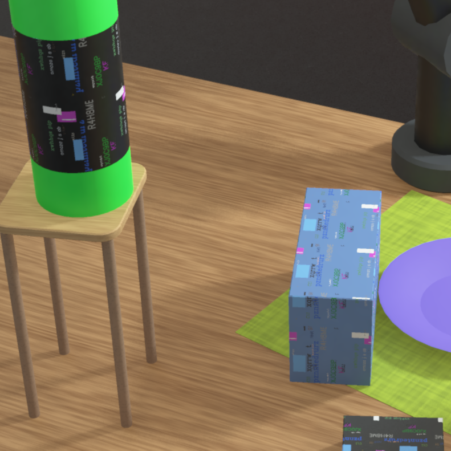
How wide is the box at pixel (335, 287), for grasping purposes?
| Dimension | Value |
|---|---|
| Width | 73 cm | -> About 73 millimeters, going by the photo. Is 73 cm a typo?
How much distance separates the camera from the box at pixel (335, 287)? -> 1151 millimeters.
